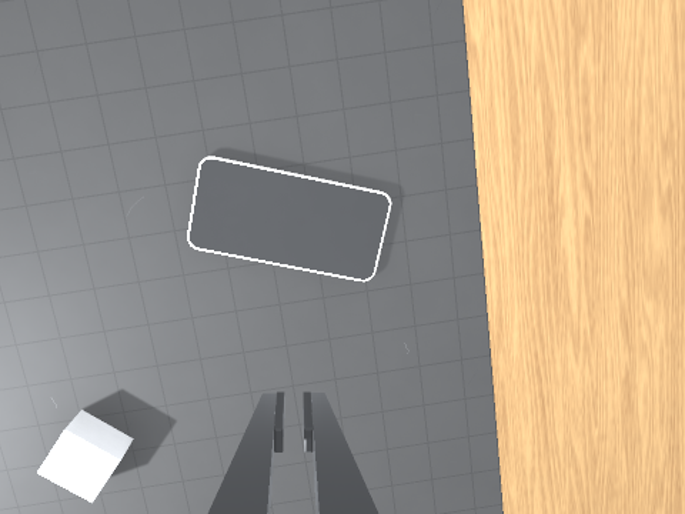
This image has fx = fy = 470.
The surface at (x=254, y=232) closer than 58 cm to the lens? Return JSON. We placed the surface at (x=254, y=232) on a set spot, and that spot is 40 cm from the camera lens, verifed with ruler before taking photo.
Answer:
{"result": true}
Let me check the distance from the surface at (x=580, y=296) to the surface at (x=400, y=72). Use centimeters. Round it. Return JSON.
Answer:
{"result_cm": 138}
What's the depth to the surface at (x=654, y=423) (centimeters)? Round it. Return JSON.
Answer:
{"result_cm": 167}
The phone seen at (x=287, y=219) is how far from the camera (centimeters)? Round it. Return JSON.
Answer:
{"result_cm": 40}
